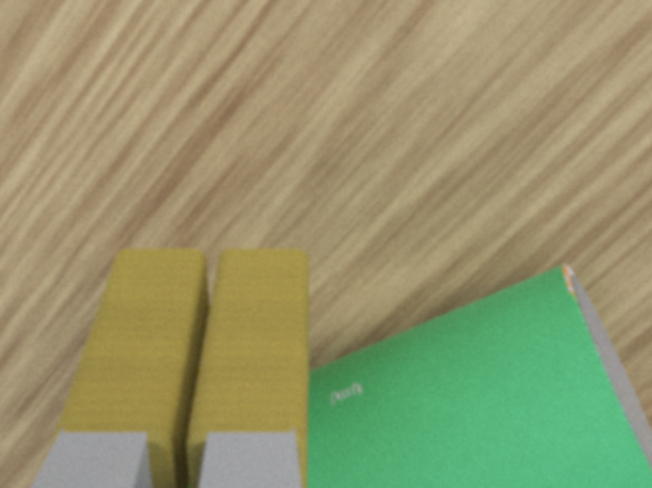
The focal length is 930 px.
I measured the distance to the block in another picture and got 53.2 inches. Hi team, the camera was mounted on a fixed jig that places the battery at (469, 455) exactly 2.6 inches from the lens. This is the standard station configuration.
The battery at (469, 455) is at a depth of 2.6 inches.
